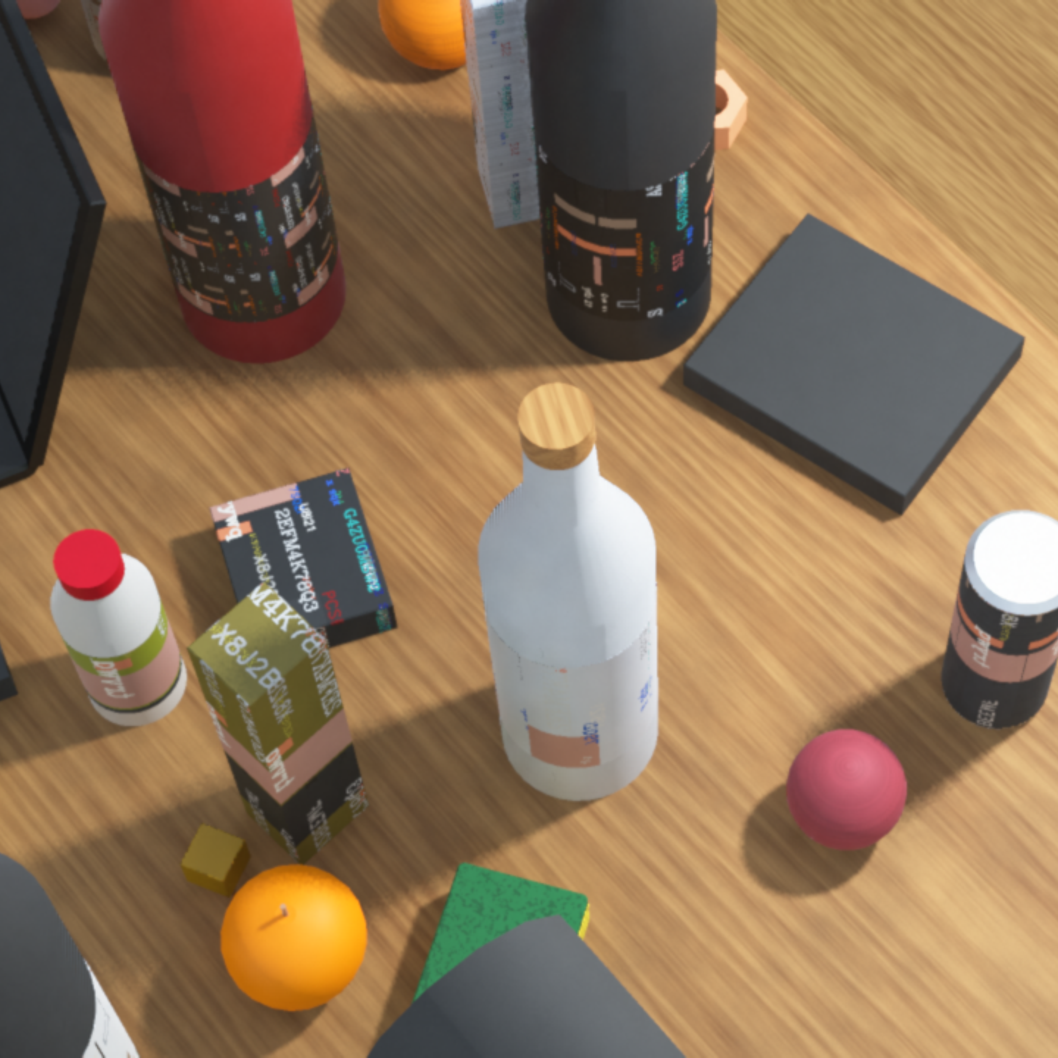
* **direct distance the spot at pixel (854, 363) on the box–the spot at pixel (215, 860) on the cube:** 41 centimetres.
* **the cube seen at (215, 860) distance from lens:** 128 centimetres.
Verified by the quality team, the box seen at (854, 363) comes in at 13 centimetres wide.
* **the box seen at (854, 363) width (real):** 13 centimetres.
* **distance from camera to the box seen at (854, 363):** 133 centimetres.
